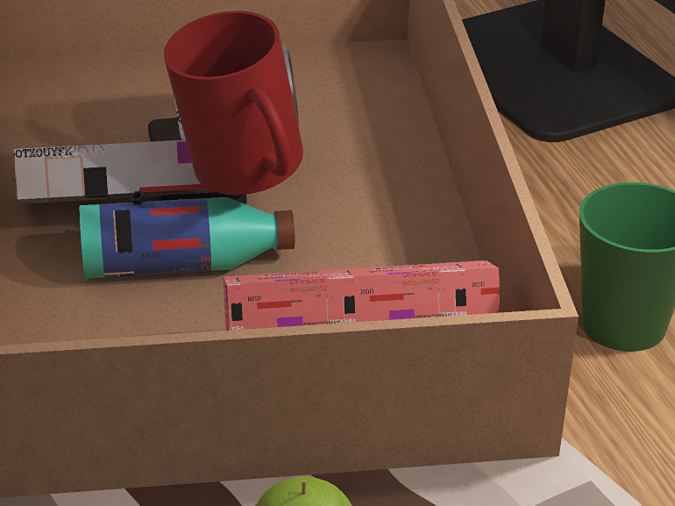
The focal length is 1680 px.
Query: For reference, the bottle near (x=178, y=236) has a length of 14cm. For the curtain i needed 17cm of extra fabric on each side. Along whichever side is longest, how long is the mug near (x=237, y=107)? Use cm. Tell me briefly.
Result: 11.6 centimeters end to end.
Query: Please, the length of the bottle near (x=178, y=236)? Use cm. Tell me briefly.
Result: From what you told me, 14 centimeters.
